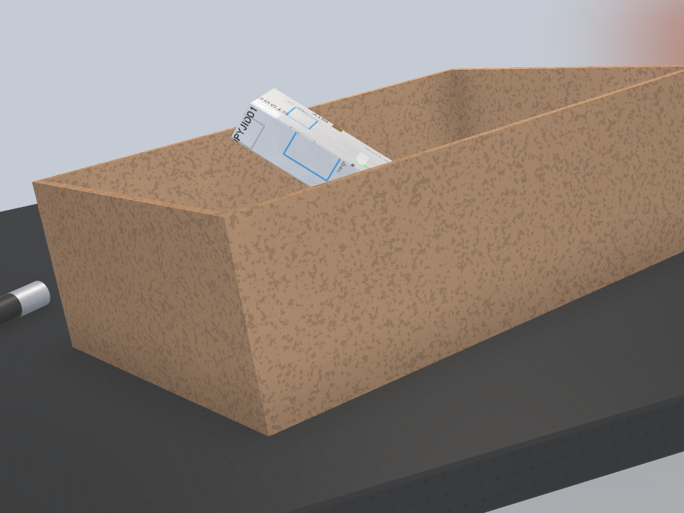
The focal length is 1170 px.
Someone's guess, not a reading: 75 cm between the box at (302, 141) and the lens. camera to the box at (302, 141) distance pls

The camera is separated from the box at (302, 141) by 74.1 cm.

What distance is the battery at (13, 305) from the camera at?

In camera coordinates, the battery at (13, 305) has a depth of 90.8 cm.

